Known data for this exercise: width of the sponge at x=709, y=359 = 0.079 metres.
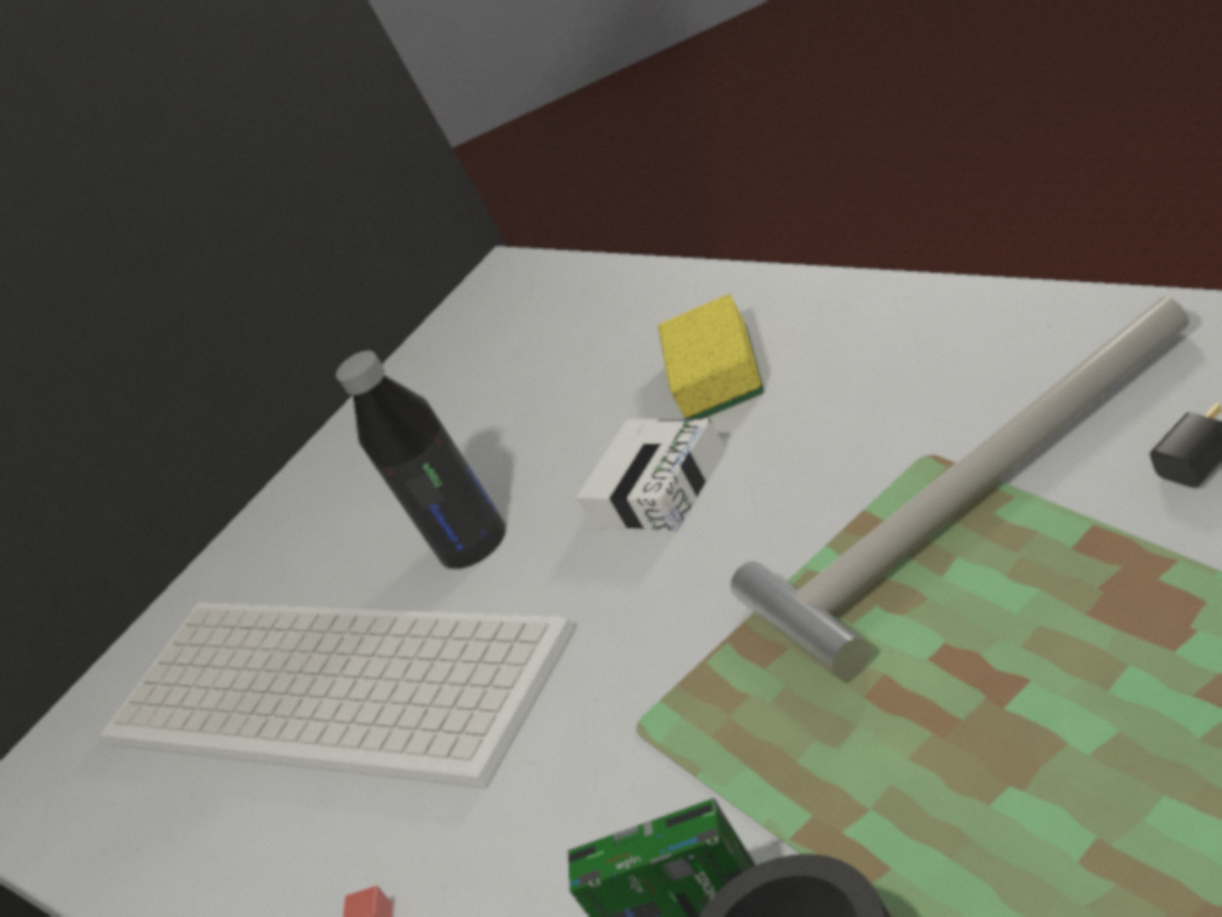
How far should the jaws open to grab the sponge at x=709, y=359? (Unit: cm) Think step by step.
Actual size = 7.9 cm, as given
There's nothing to calculate: the width is 7.9 cm.
